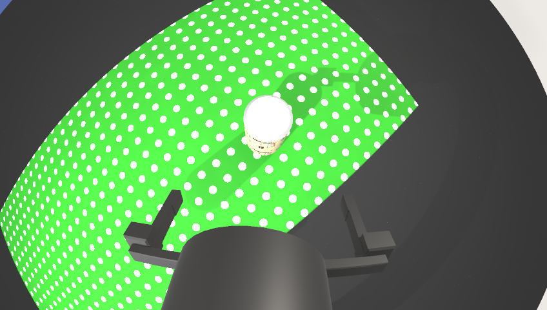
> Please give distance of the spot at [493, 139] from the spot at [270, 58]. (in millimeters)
Roughly 2089 mm
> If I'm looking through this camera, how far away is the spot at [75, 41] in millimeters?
Roughly 1100 mm
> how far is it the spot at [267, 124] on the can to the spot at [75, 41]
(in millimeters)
Roughly 1901 mm
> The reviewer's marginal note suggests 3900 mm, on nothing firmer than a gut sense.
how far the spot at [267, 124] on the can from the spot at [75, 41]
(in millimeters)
Roughly 1901 mm
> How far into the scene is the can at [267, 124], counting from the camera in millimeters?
Roughly 291 mm
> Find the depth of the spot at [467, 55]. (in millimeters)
Roughly 1402 mm
